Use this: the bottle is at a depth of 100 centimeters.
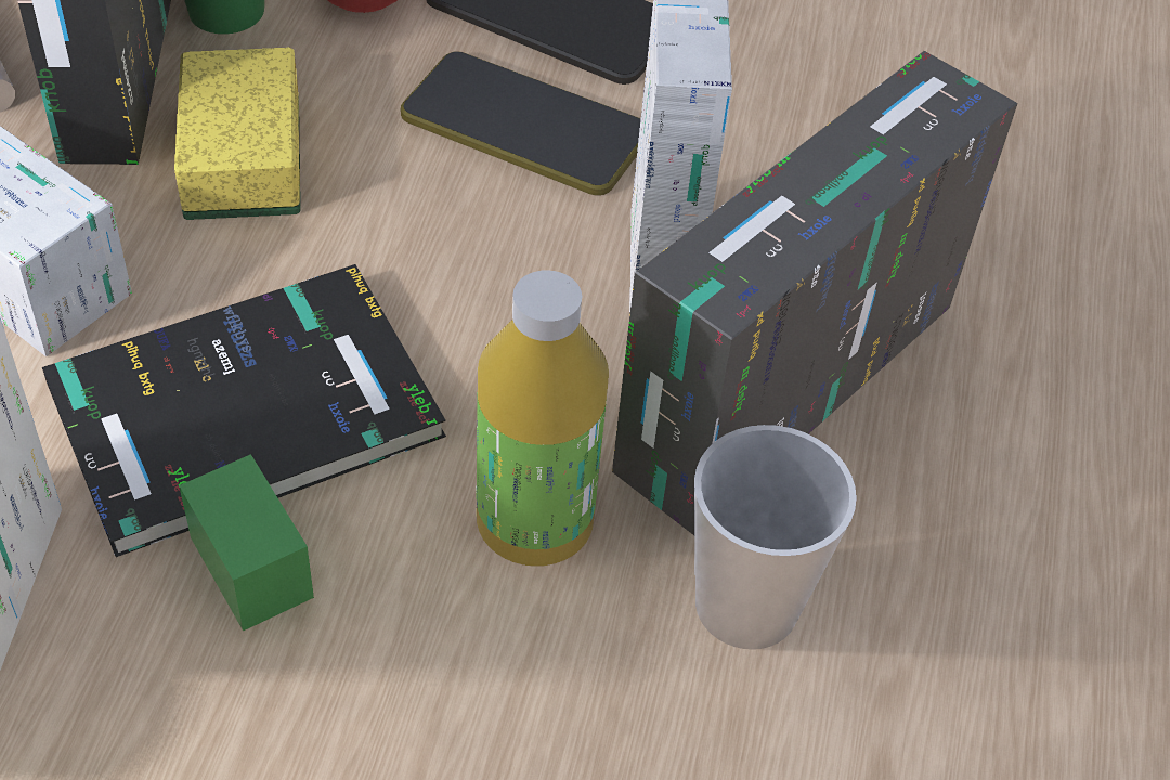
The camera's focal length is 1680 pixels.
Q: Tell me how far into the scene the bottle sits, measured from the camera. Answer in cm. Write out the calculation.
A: Depth ≈ 100.0 cm, as given
No estimate is needed, so the answer is 100.0 cm.
